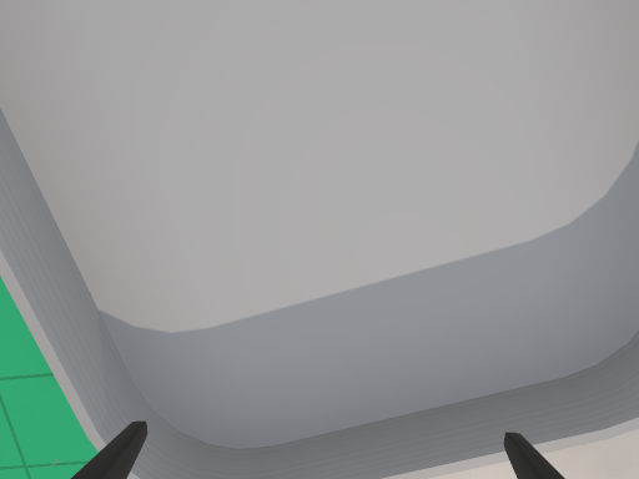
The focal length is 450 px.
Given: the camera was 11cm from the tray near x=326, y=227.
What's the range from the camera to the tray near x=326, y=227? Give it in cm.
11
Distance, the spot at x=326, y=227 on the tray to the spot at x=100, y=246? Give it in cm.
5.7
